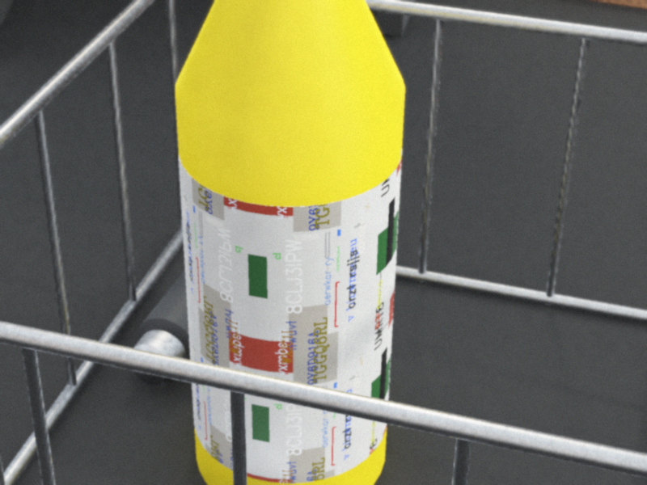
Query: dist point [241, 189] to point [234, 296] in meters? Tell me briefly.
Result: approx 0.035 m
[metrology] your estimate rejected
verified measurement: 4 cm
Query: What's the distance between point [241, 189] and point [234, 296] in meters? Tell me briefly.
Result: You said it's 0.04 m.
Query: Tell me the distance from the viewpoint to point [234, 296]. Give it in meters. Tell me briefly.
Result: Depth: 0.397 m.
